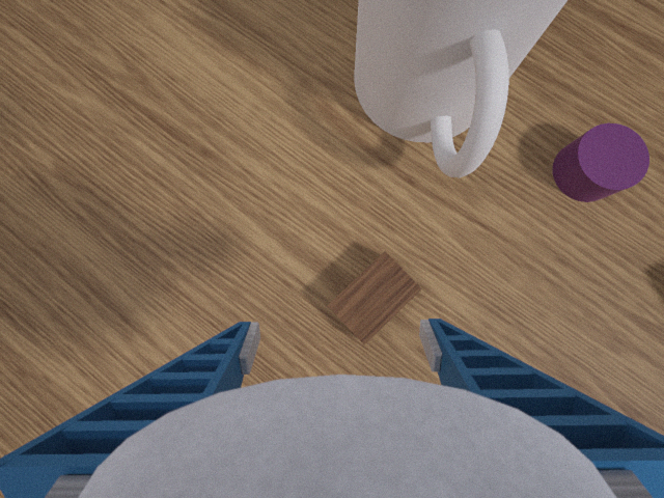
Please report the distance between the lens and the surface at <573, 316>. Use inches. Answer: 7.5
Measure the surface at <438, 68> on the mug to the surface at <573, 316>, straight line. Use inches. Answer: 5.6
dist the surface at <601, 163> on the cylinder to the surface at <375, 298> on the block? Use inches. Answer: 5
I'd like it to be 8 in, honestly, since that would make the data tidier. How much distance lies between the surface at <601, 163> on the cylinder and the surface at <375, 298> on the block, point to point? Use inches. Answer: 5
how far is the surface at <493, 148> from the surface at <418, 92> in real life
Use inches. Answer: 2.7
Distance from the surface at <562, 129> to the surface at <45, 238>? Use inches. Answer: 11.6
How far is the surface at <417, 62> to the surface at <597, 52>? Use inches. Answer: 5.6
